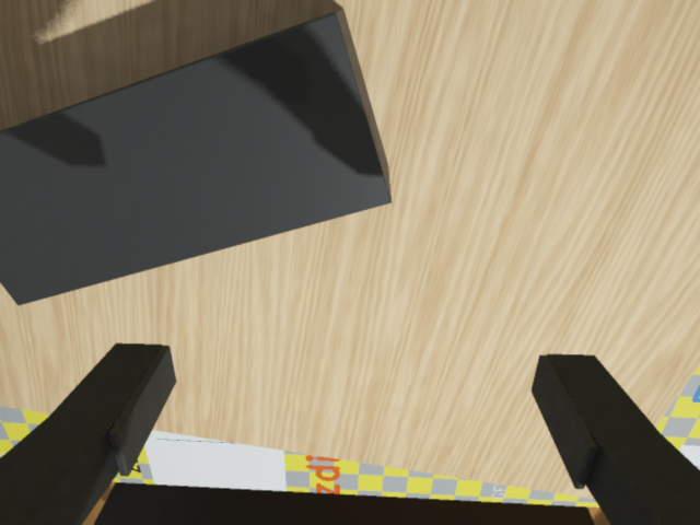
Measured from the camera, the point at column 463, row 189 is 7.5 inches away.
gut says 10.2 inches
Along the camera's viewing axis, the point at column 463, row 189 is 7.5 inches out.
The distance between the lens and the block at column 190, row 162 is 5.8 inches.
